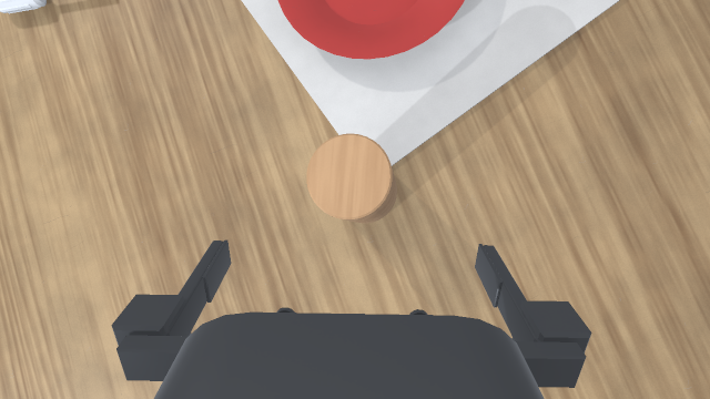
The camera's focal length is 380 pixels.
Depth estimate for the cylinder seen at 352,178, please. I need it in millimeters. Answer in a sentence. Seen from the camera, the cylinder seen at 352,178 lies at a depth of 212 mm.
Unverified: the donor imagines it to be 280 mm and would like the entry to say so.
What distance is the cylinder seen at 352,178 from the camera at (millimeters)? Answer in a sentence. The cylinder seen at 352,178 has a depth from the camera of 212 mm.
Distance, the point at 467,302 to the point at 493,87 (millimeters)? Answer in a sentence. The straight-line distance between the point at 467,302 and the point at 493,87 is 158 mm.
